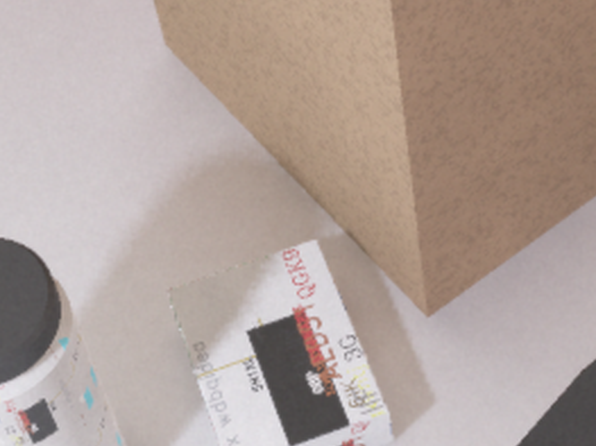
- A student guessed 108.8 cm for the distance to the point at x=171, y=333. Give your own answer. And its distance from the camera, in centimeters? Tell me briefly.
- Estimated at 84.8 cm.
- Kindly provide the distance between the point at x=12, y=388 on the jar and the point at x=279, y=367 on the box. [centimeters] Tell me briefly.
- Estimated: 13.7 cm.
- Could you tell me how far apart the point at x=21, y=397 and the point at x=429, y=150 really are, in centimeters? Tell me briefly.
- Somewhere around 17.7 cm.
